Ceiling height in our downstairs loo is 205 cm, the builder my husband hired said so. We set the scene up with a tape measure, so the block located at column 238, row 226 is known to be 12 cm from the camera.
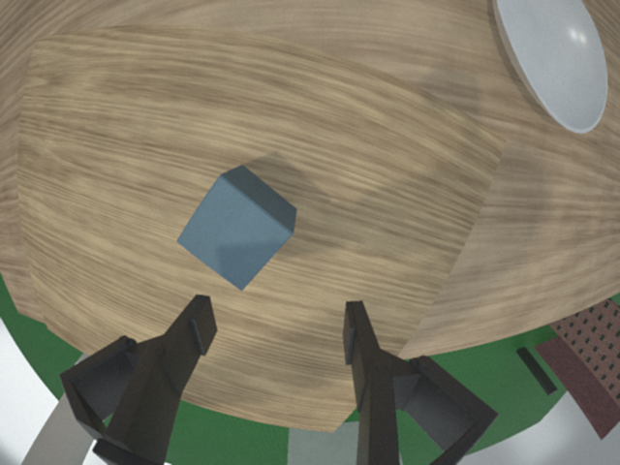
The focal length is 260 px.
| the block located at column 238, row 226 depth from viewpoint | 12 cm |
